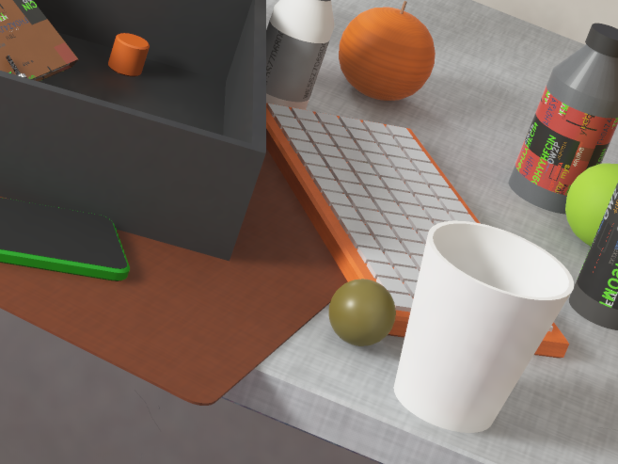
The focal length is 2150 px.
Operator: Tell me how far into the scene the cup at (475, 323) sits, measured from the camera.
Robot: Estimated at 46.4 inches.
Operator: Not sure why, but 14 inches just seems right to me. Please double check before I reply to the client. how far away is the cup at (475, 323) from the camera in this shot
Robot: Roughly 46.4 inches.
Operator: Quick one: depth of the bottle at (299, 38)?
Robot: The camera is 60.5 inches from the bottle at (299, 38).
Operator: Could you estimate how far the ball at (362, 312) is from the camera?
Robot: 49.2 inches, roughly.
